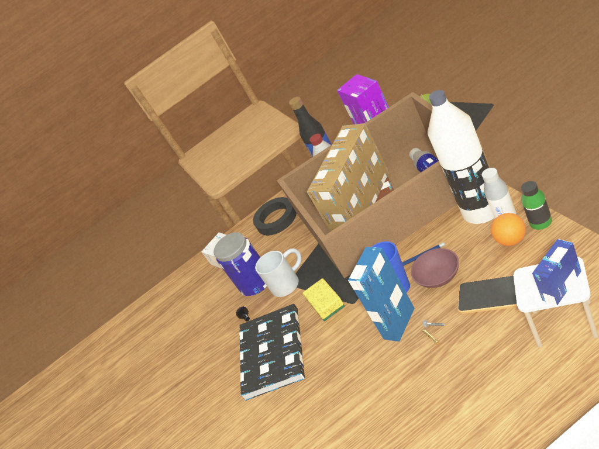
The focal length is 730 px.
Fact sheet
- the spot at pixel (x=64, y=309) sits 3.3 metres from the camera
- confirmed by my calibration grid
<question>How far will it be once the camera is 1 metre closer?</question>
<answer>2.3 metres</answer>
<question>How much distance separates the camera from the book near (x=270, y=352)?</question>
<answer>1.46 metres</answer>
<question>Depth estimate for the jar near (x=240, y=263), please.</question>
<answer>1.57 metres</answer>
